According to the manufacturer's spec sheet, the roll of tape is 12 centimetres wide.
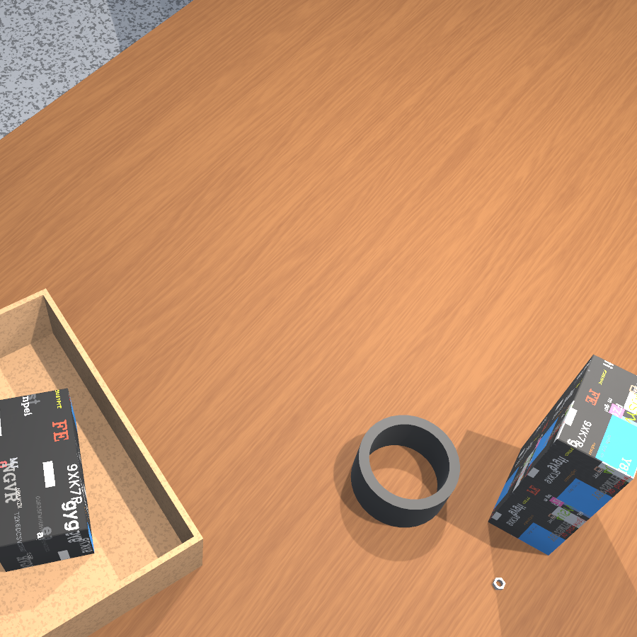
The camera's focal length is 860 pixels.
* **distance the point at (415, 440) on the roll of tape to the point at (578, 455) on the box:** 26.2 centimetres
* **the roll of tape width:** 12 centimetres
